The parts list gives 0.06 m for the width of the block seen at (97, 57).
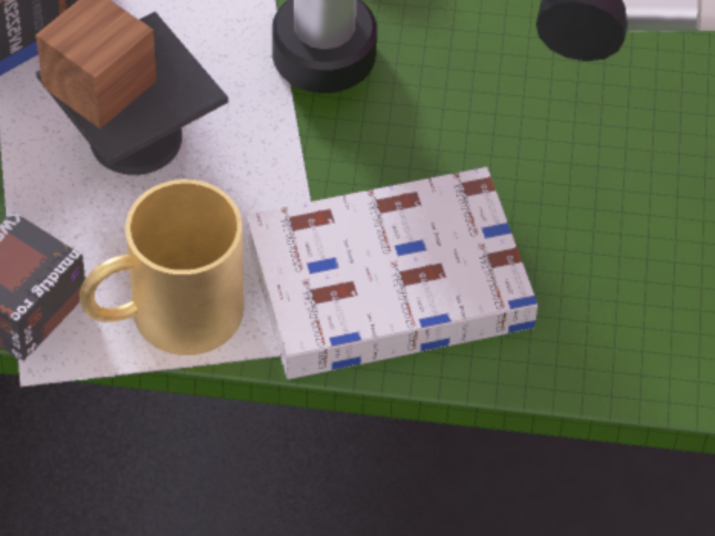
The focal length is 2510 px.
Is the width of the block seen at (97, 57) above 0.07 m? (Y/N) N
